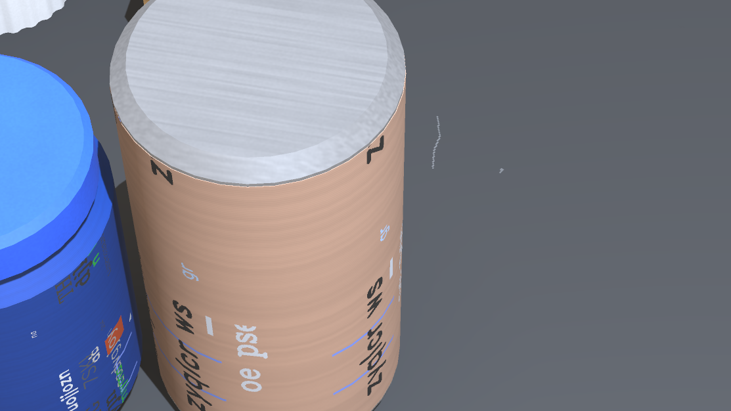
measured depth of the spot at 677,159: 0.54 m
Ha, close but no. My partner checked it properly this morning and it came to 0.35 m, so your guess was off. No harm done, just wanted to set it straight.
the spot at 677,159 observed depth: 0.35 m
